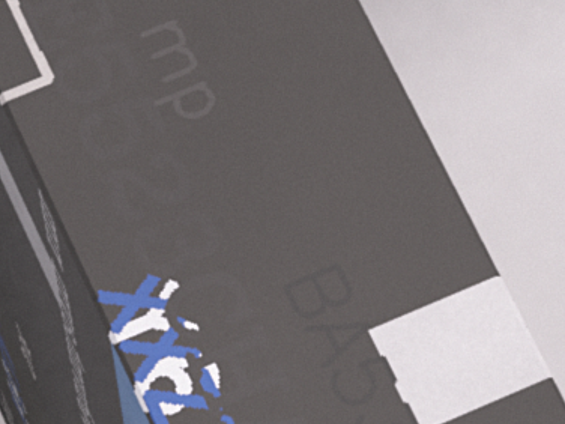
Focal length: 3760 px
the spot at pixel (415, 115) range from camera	556 mm
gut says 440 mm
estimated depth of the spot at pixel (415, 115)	556 mm
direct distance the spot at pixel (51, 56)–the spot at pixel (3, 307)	153 mm
